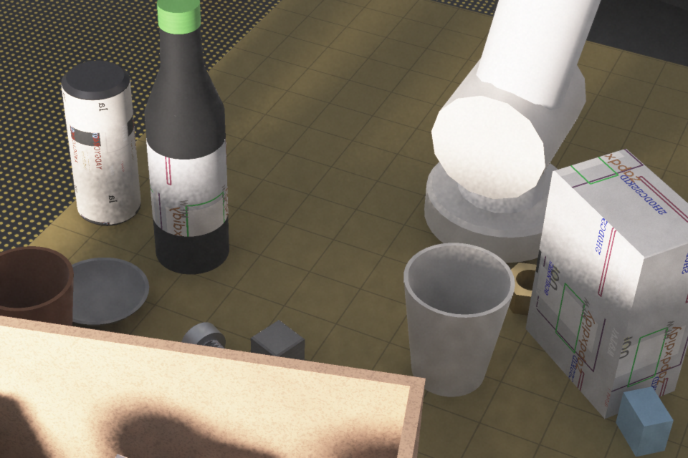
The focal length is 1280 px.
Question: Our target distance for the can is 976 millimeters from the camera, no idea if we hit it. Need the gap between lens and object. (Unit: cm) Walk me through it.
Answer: Physical size ~ 13.9 cm
Opposite edges: (93, 60), (108, 225)
Size in pixels = sqrt((108 - 93)**2 + (225 - 60)**2) = 166 px
Distance from the camera = focal length * physical size / size in pixels = 1280 * 13.9 / 166 = 107.2 cm
